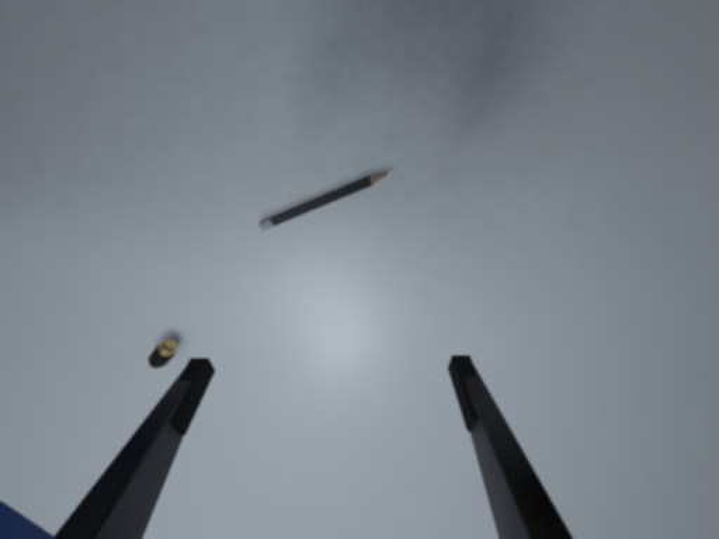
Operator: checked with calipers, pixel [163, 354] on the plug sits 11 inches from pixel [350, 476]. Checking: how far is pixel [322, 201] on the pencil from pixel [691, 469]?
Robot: 21 inches
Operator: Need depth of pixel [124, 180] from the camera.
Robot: 10.1 inches
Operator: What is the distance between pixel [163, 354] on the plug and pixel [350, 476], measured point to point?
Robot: 11 inches
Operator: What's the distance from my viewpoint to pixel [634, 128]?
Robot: 8.7 inches
